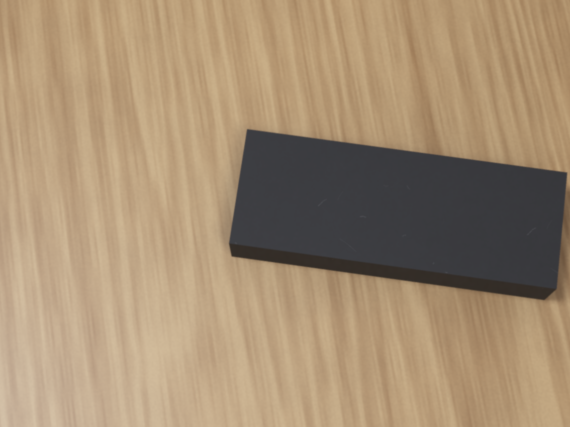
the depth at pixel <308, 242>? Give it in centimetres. approximately 35.5 centimetres
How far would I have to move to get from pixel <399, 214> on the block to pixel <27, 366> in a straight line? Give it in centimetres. approximately 11.6 centimetres
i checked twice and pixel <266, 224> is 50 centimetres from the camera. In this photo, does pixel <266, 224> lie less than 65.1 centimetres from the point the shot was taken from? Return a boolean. true
